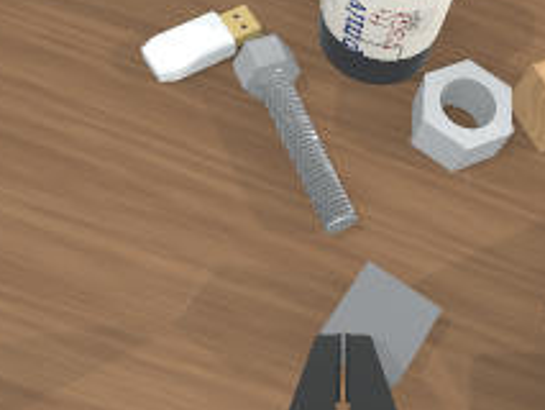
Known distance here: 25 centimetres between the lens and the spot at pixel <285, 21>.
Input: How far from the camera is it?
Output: From what you told me, 25 centimetres.
